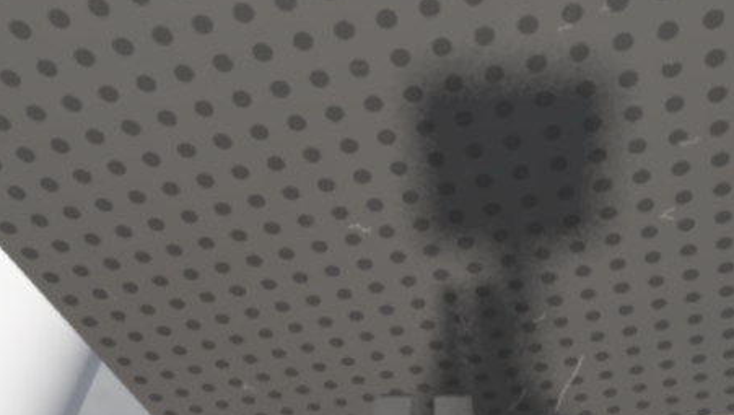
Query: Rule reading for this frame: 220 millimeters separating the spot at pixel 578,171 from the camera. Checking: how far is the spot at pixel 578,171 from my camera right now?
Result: Measured from the camera, the spot at pixel 578,171 is 220 millimeters away.
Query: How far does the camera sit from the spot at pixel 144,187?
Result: The range from the camera to the spot at pixel 144,187 is 237 millimeters.
